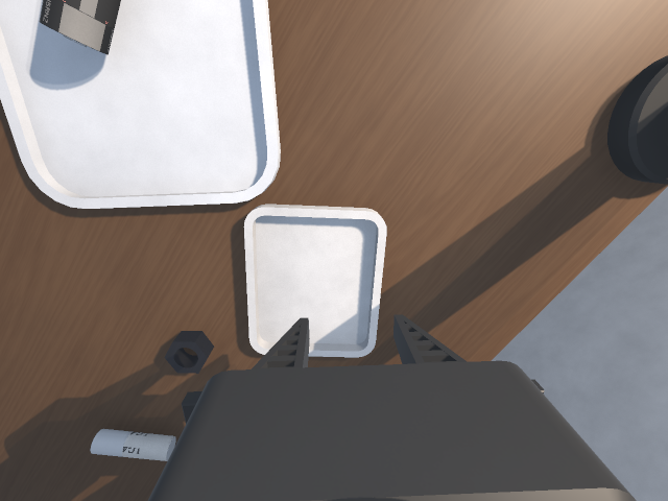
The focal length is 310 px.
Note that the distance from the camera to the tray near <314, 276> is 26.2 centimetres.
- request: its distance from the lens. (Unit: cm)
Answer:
26.2 centimetres
